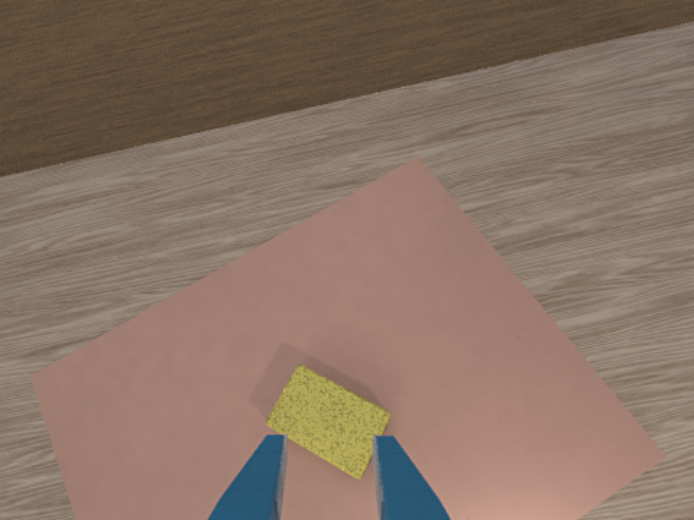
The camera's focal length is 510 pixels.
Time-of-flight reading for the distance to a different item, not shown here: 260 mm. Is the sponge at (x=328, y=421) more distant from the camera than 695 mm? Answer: No.
